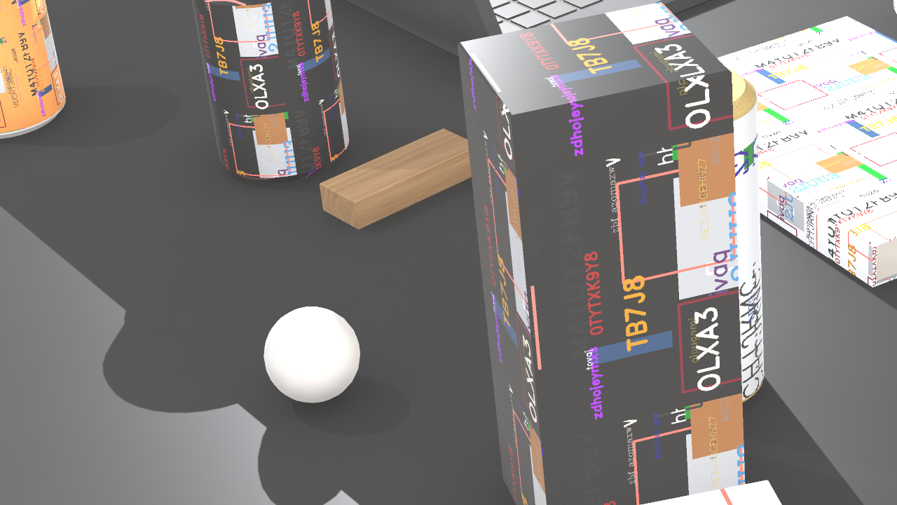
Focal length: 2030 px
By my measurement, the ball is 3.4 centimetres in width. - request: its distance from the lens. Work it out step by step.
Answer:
Actual span = 3.4 cm (given)
Edges: (278, 388), (346, 320)
Apparent span = sqrt((346 - 278)^2 + (388 - 320)^2) = 96 px
Distance from the camera = focal length * actual span / apparent span = 2030 * 3.4 / 96 = 71.9 cm
